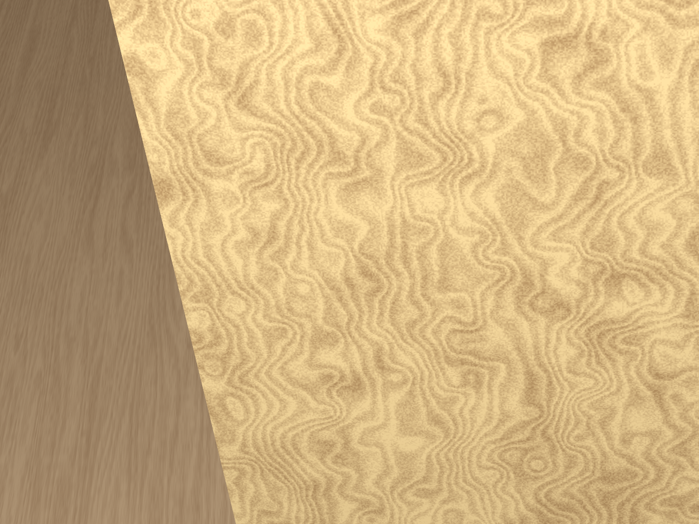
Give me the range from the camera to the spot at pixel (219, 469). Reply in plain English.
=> That's 30.5 in.
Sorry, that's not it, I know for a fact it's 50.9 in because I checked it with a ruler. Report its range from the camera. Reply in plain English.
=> The depth is 50.9 in.
